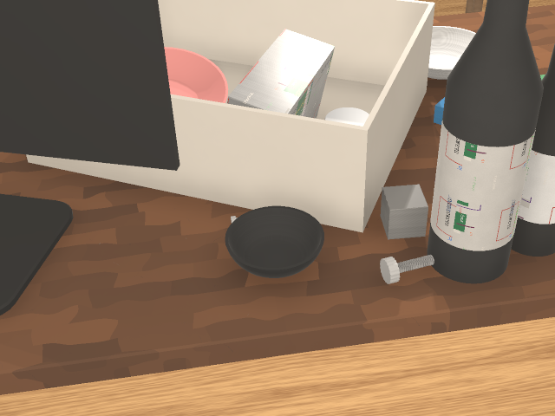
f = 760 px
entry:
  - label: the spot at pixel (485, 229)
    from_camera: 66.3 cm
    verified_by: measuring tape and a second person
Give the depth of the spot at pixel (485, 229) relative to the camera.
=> 66.3 cm
